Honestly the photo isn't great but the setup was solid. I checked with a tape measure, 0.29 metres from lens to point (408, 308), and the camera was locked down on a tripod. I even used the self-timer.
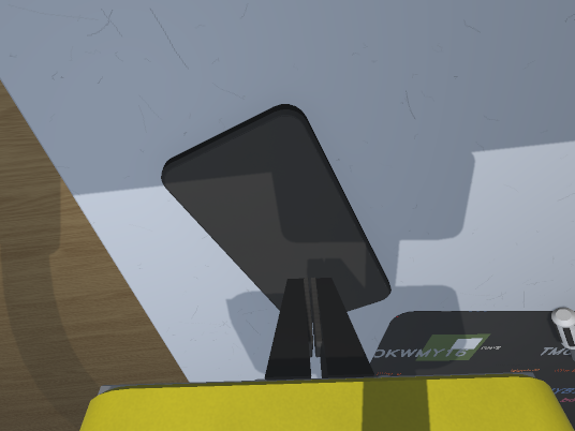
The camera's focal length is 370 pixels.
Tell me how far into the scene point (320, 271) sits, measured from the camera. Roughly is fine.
around 0.24 metres
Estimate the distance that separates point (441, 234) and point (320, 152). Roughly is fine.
around 0.11 metres
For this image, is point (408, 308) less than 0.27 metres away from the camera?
nope
